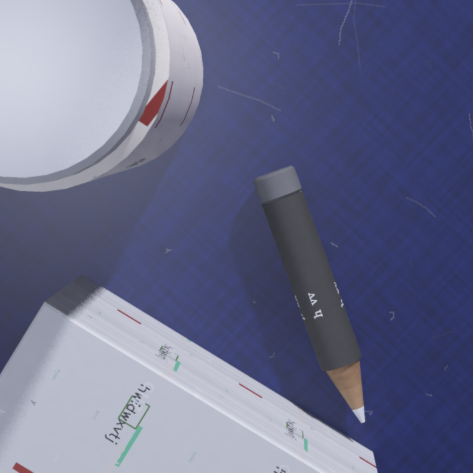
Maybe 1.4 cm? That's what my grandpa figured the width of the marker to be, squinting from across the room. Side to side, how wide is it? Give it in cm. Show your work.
Depth ≈ 43.5 cm
Opposite edges: (298, 304), (338, 289)
Size in pixels = √((338 - 298)² + (304 - 289)²) = 43 px
Focal length ≈ 1150 px
Actual size = depth · size in pixels / focal length = 43.5 · 43 / 1150 = 1.6 cm
